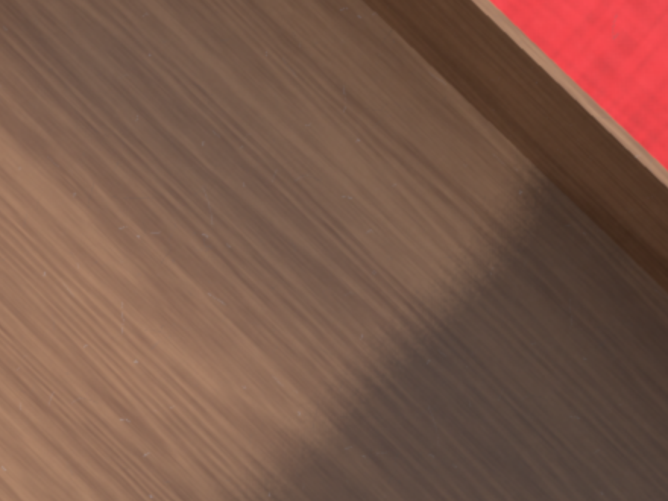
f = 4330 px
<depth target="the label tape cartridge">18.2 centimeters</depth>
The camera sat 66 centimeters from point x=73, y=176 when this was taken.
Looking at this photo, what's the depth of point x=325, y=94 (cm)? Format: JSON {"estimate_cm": 66.3}
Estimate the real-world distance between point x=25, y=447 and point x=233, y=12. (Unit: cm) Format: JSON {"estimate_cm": 7.4}
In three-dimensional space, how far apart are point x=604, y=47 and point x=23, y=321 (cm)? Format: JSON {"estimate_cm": 9.9}
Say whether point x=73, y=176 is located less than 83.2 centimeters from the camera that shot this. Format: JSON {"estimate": true}
